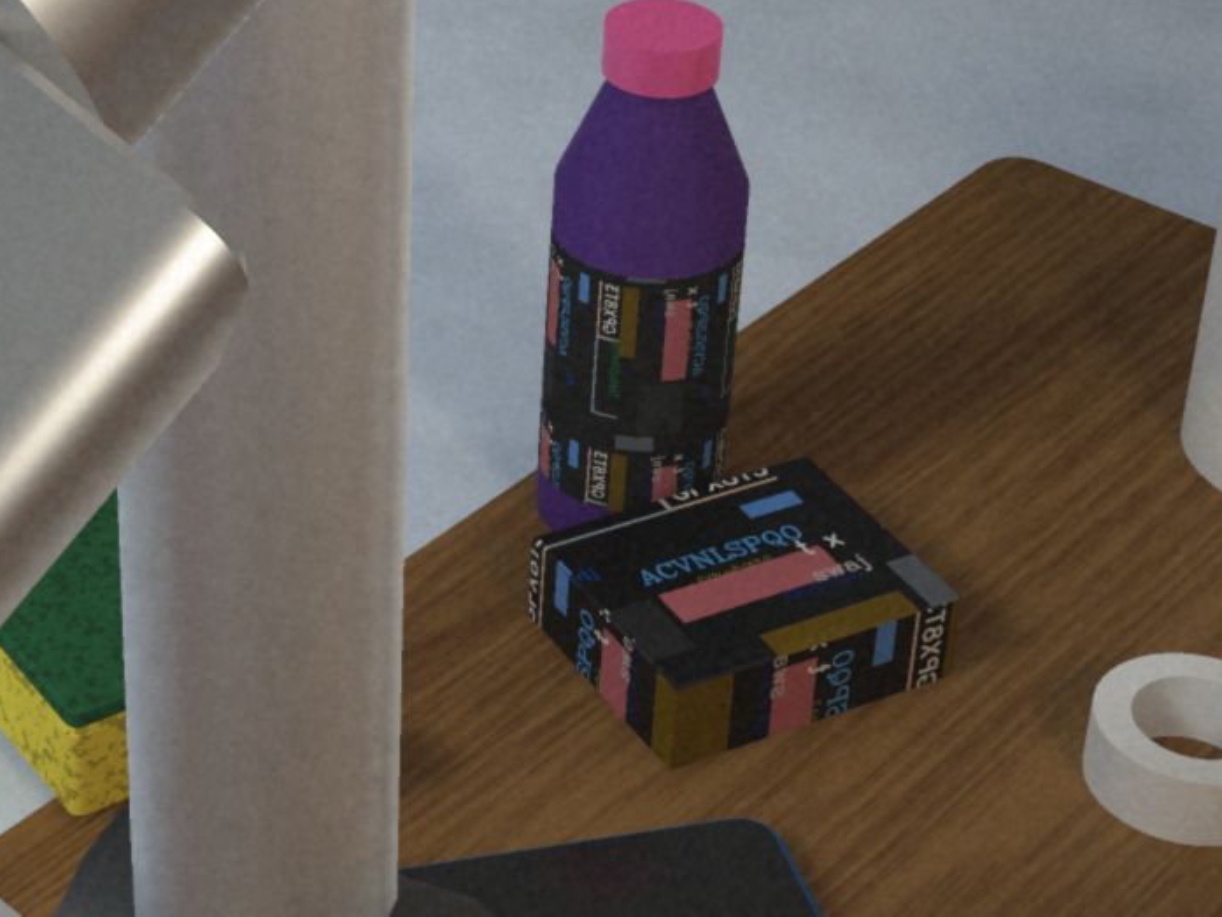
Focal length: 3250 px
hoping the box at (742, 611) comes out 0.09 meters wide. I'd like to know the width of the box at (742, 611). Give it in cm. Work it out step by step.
Distance from the camera: about 82.8 cm
Edge pixels: (574, 663), (910, 551)
Apparent size = sqrt((910 - 574)^2 + (663 - 551)^2) = 354 px
Actual size = distance from the camera * apparent size / focal length = 82.8 * 354 / 3250 = 9.0 cm
